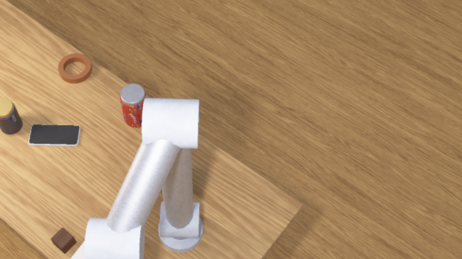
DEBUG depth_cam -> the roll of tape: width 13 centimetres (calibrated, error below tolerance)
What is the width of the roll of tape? 13 centimetres
